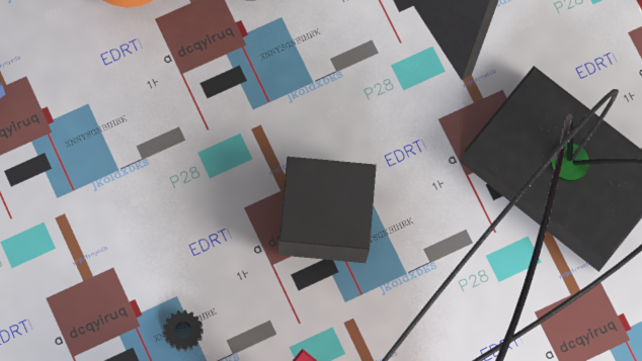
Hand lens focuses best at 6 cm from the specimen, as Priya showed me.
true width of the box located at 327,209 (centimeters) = 6
